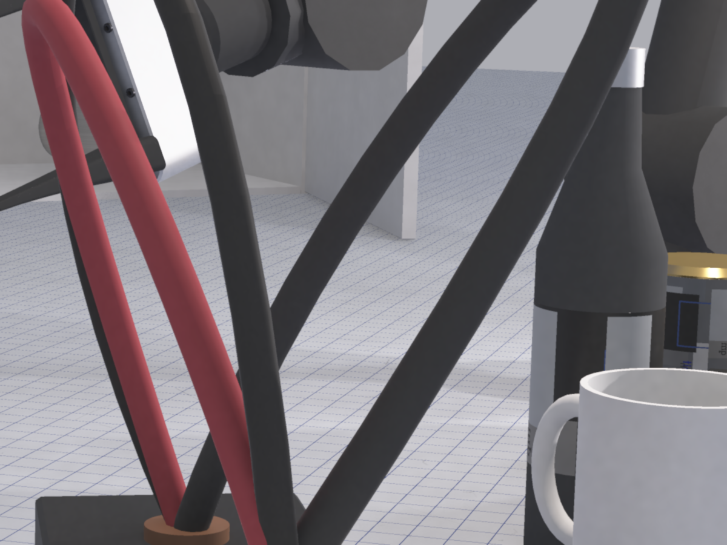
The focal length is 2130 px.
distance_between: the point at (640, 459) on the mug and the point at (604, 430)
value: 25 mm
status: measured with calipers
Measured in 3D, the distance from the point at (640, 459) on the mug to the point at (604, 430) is 25 mm.
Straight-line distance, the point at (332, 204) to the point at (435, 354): 165 mm.
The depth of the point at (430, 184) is 3361 mm.
